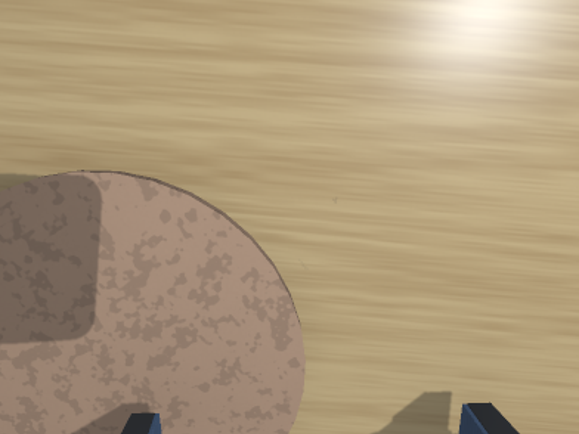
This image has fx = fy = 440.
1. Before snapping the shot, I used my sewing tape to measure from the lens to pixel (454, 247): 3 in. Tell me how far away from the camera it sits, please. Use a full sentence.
The camera sees pixel (454, 247) at a depth of 3 in.
